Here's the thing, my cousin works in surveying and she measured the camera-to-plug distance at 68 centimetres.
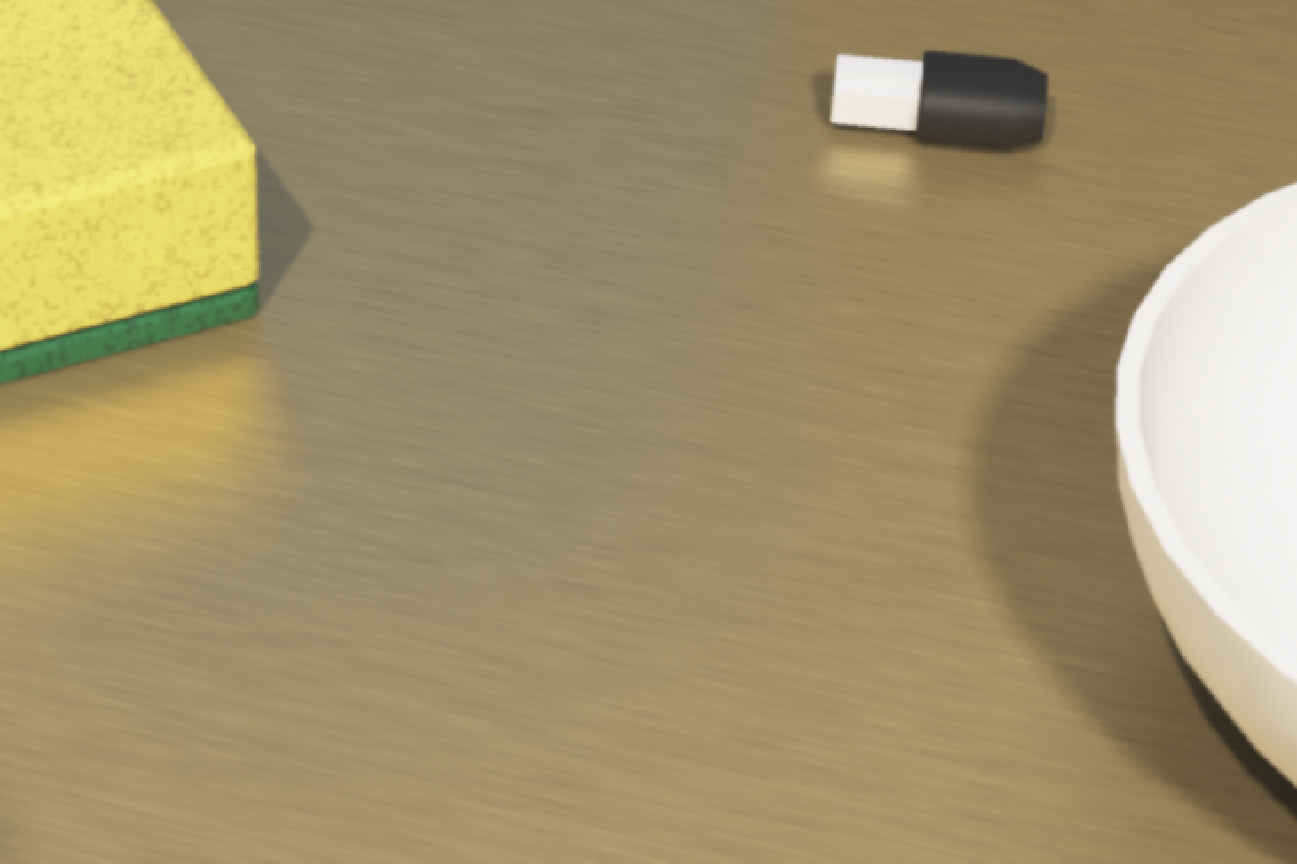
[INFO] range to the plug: 68 centimetres
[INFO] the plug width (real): 1.8 centimetres
